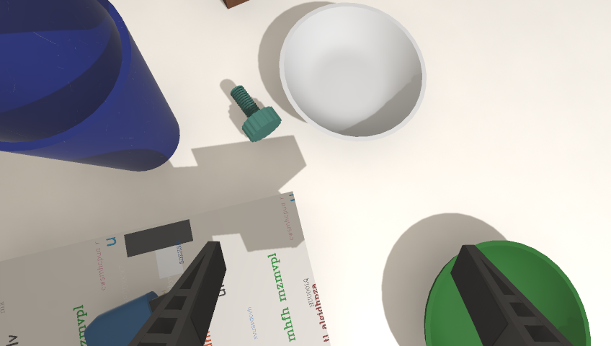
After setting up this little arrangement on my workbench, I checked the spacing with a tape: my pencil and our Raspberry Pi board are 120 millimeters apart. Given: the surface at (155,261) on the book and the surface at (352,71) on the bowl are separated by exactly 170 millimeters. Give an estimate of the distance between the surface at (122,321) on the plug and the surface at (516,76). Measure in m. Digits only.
0.297
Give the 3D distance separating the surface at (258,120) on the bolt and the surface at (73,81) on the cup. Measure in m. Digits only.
0.096
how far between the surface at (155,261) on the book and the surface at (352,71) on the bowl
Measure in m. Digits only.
0.17
